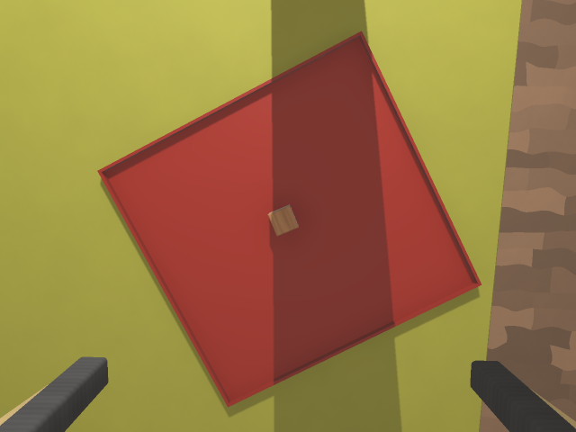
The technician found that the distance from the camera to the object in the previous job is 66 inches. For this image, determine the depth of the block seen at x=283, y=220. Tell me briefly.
Depth: 15.2 inches.
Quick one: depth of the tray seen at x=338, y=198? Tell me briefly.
Roughly 16.1 inches from the viewpoint.
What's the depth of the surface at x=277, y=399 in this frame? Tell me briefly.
Roughly 17.1 inches.
